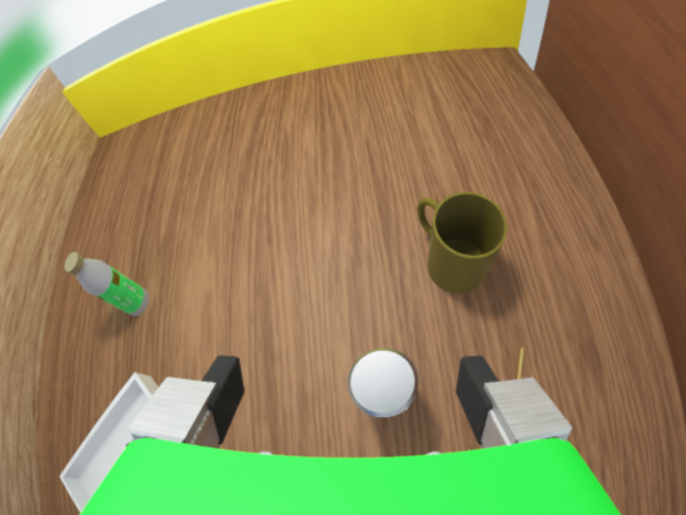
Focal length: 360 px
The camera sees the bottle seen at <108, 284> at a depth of 437 mm.
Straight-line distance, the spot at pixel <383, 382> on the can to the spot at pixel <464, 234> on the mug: 253 mm.
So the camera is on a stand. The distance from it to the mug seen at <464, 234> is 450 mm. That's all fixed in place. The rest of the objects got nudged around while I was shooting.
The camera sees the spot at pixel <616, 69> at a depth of 424 mm.
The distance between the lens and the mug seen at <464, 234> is 450 mm.
